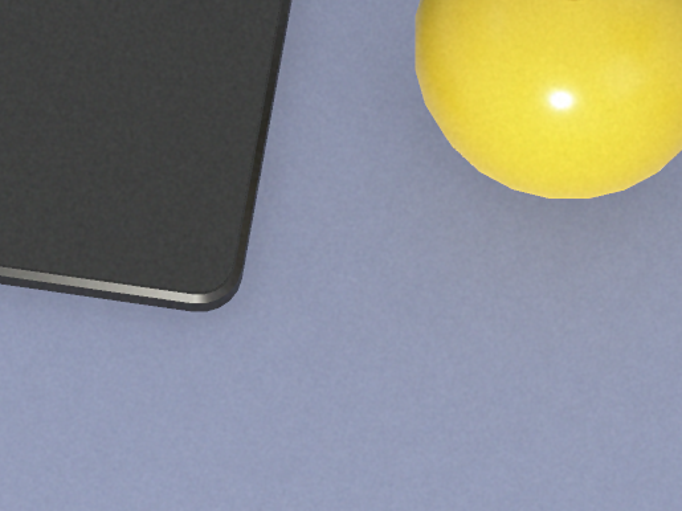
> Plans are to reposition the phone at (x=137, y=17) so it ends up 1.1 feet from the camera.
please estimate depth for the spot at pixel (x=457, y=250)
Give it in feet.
4.4 feet
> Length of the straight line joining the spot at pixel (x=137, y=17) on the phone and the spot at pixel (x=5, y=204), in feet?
0.2 feet
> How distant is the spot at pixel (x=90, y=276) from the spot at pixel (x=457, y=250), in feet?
0.3 feet
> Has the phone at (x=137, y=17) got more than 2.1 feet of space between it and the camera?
yes
